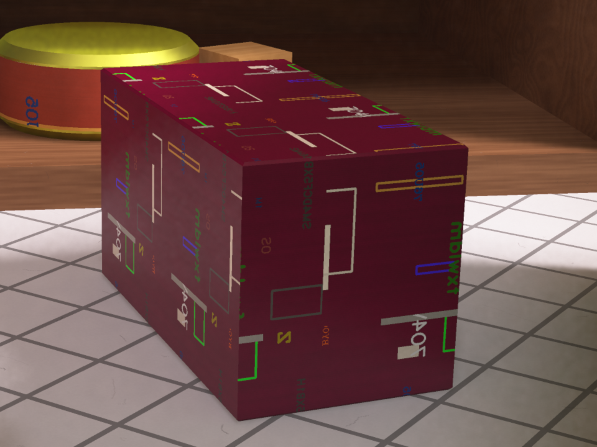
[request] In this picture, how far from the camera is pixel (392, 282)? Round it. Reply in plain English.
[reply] Approximately 16 inches.
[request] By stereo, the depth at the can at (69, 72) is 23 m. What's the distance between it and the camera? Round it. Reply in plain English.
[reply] 23 m can't be right. It looks like about 23 inches.
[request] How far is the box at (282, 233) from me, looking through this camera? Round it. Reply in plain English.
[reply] Roughly 15 inches from the viewpoint.
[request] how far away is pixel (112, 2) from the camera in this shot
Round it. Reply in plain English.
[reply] It's roughly 32 inches from the lens.
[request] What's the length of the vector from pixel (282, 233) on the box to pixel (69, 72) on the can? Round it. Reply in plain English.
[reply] ~9 inches
